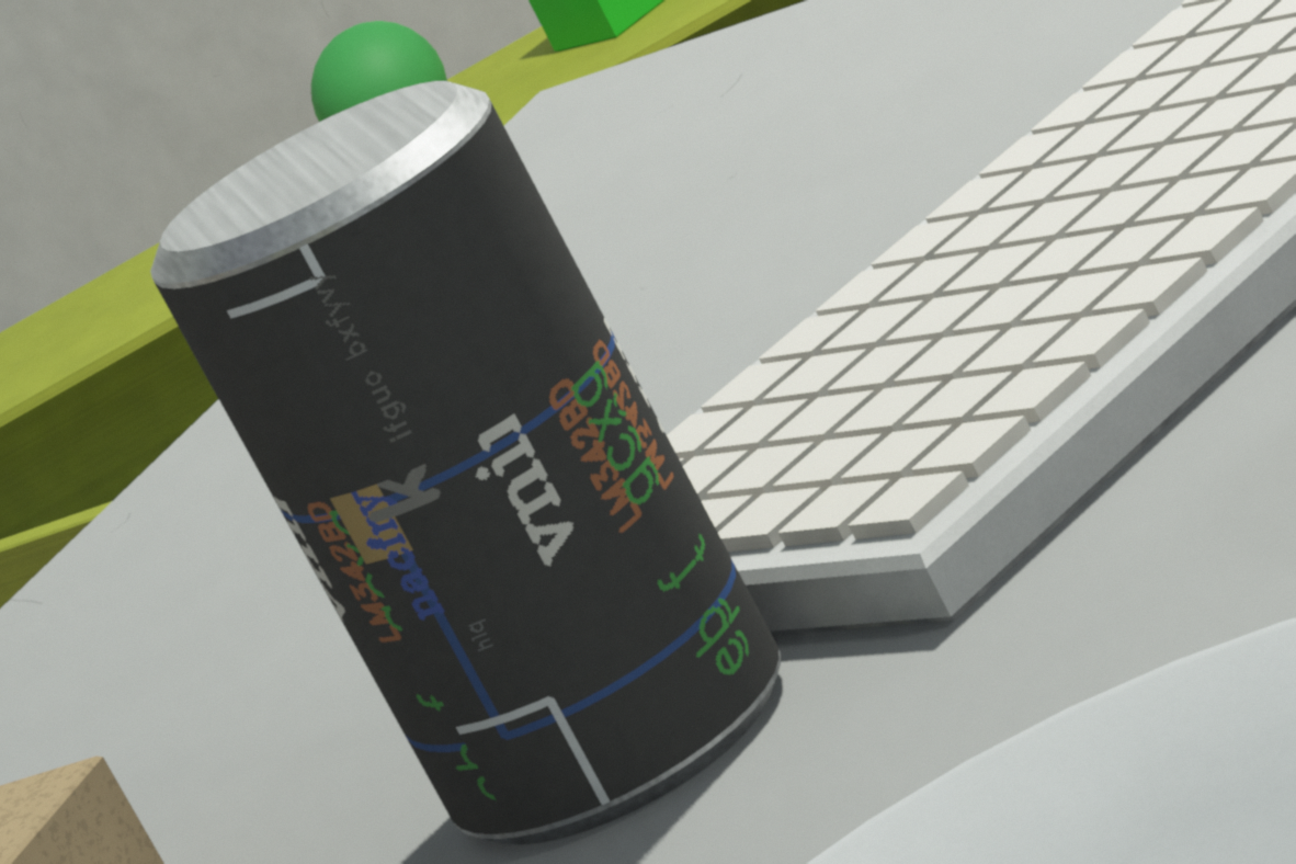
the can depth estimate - 83.5 cm
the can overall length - 13.3 cm
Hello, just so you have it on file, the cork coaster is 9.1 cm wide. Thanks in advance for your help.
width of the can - 6.5 cm
